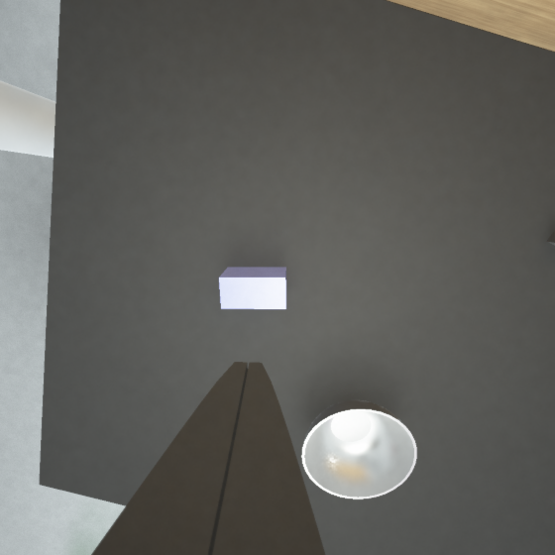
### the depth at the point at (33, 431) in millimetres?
Approx. 1644 mm.

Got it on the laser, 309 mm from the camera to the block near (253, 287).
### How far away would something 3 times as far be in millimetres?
927 mm.

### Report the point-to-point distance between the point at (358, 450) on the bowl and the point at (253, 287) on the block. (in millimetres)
Approx. 287 mm.

